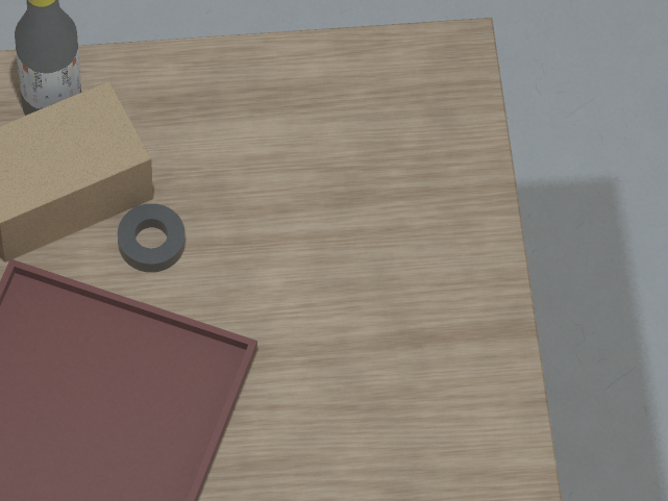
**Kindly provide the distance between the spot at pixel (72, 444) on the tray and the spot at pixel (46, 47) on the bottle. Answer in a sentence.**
Between the spot at pixel (72, 444) on the tray and the spot at pixel (46, 47) on the bottle, the distance is 0.38 m.

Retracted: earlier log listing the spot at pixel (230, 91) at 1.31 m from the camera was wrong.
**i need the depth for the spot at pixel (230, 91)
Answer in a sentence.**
Along the camera's viewing axis, the spot at pixel (230, 91) is 2.95 m out.

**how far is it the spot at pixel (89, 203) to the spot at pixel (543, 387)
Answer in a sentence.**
Taking depth into account, the spot at pixel (89, 203) and the spot at pixel (543, 387) are 0.47 m apart.

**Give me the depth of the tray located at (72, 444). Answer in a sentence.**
The camera sees the tray located at (72, 444) at a depth of 2.77 m.

